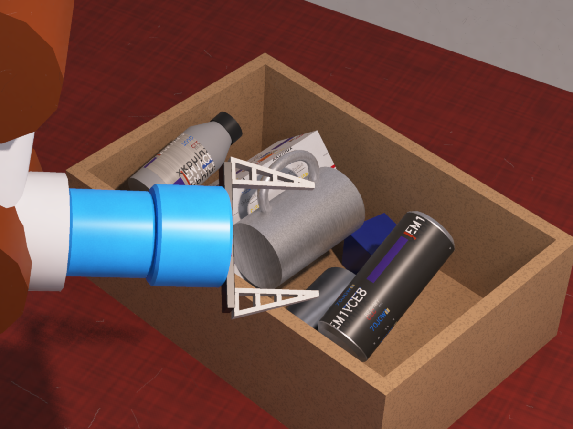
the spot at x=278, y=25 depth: 186.9 cm.
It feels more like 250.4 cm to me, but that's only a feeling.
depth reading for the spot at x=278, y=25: 186.9 cm.
